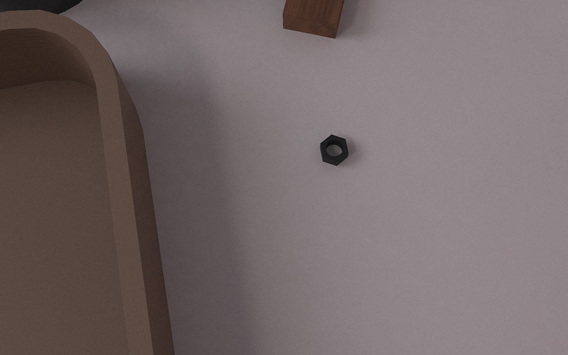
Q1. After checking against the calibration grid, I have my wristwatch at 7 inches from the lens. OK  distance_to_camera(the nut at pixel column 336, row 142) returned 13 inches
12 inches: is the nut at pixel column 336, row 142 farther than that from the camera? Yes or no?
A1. yes

